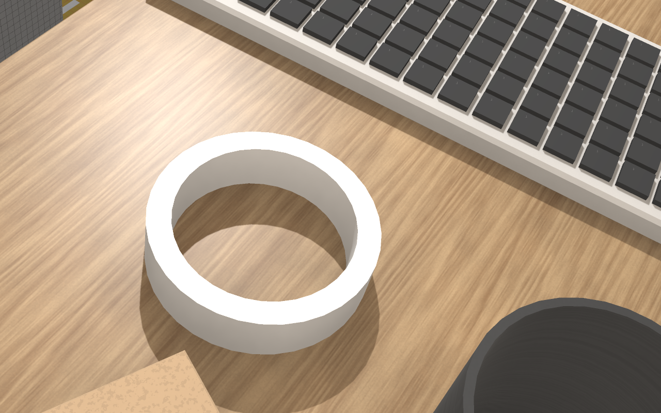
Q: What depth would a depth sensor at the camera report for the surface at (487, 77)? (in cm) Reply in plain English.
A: The surface at (487, 77) has a depth from the camera of 44.9 cm.
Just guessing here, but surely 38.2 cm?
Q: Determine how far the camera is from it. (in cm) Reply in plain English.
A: The depth at the surface at (487, 77) is 44.9 cm.
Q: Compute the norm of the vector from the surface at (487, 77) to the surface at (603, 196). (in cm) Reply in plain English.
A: In the real scene, the surface at (487, 77) and the surface at (603, 196) are separated by 8.6 cm, point to point.
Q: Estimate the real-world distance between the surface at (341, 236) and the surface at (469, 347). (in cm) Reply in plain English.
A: The direct distance between the surface at (341, 236) and the surface at (469, 347) works out to 7.3 cm.
